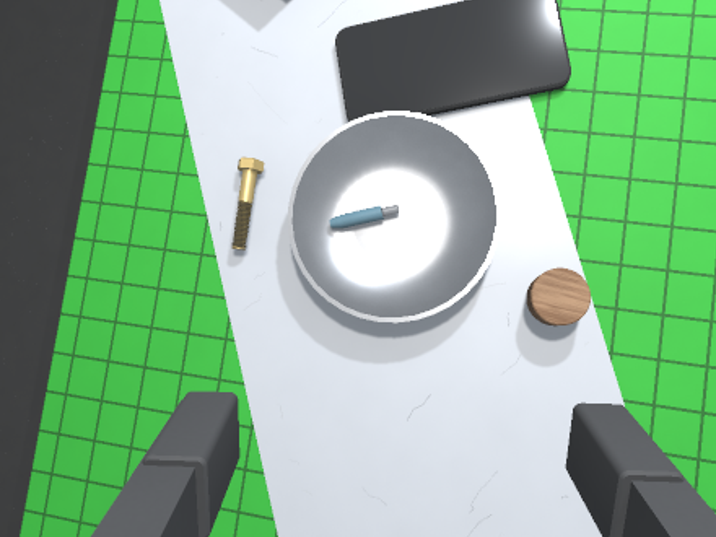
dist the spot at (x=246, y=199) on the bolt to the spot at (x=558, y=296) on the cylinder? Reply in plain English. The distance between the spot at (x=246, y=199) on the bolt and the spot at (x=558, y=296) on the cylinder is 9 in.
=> It comes to 9 in.
